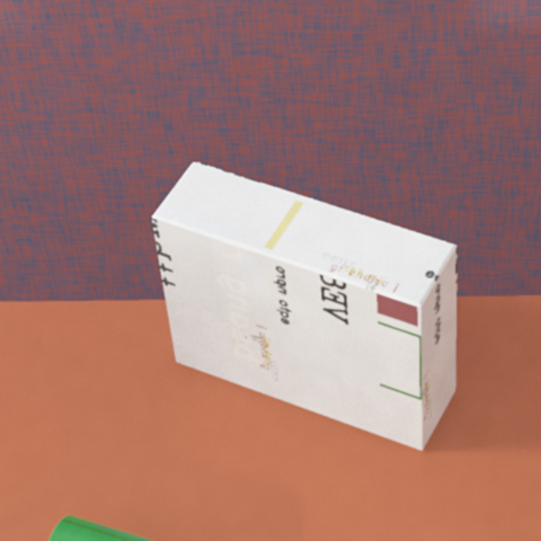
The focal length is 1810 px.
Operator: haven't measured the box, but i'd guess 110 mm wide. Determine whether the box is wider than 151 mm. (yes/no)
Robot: No
